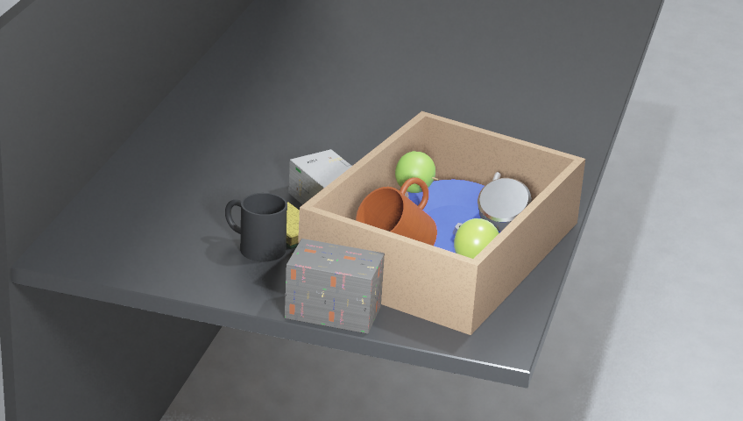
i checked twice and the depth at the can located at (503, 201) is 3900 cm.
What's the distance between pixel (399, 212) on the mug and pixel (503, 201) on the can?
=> approx. 17 cm
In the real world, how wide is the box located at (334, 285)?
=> approx. 14 cm
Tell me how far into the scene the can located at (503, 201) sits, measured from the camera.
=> It looks closer to 272 cm, so I'd double-check that 3900 cm.
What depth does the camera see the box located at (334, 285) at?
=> approx. 251 cm
